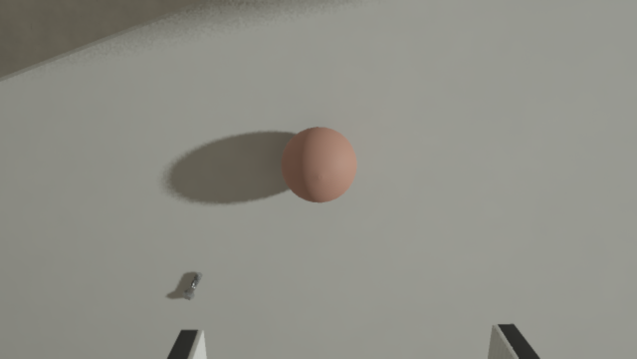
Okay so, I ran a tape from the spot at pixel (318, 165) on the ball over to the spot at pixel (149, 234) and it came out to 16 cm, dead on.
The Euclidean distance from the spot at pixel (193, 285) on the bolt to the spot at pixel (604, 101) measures 34.8 cm.
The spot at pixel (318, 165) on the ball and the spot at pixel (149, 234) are 16 cm apart.
